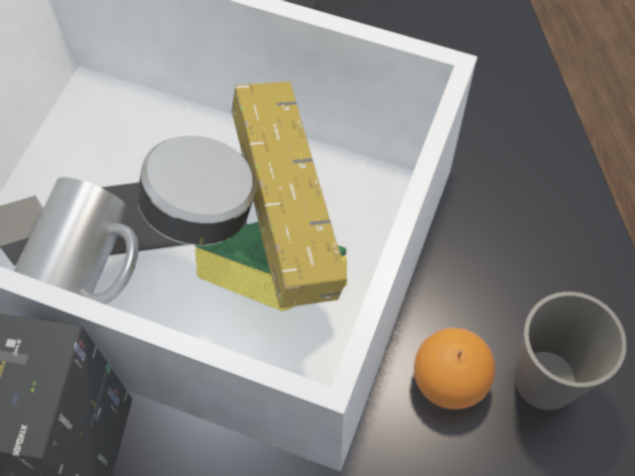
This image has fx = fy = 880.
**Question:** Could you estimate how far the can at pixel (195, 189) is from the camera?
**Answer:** 0.634 metres.

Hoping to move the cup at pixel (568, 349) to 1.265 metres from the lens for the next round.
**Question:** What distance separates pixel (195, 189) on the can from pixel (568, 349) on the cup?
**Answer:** Estimated: 0.335 metres.

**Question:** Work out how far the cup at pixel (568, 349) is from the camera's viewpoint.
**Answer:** It's roughly 0.732 metres from the lens.

